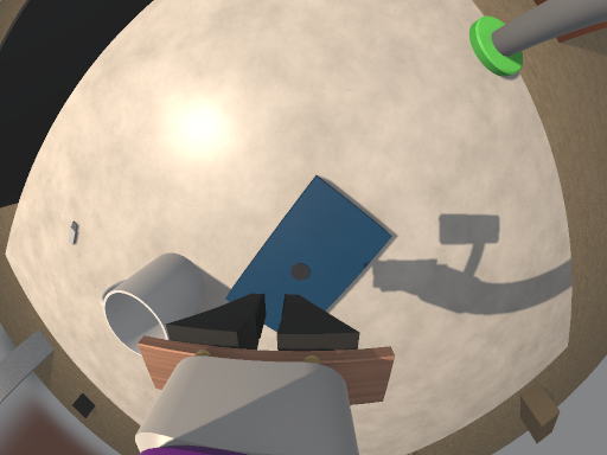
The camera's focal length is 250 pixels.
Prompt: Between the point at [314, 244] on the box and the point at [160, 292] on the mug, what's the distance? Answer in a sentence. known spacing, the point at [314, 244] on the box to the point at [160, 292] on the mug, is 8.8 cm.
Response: The straight-line distance between the point at [314, 244] on the box and the point at [160, 292] on the mug is 8.8 cm.

